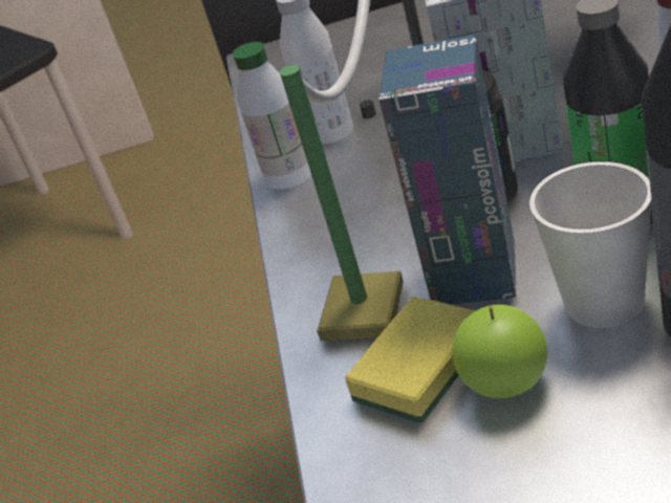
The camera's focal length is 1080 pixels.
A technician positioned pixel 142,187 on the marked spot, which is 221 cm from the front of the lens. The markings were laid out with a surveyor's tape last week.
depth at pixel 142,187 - 221 cm
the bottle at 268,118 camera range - 88 cm
